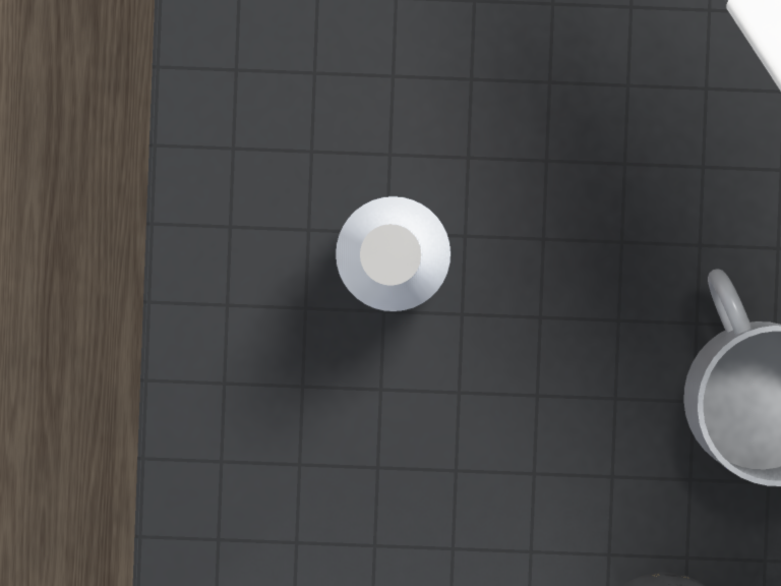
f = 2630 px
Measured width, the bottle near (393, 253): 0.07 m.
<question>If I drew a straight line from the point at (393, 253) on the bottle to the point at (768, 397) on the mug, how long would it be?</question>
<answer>0.39 m</answer>
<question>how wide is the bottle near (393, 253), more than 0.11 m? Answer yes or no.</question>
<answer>no</answer>
